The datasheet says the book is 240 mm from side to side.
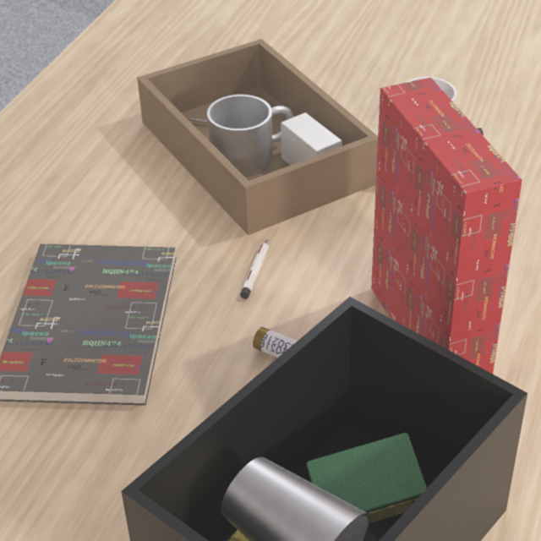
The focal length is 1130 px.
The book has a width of 240 mm.
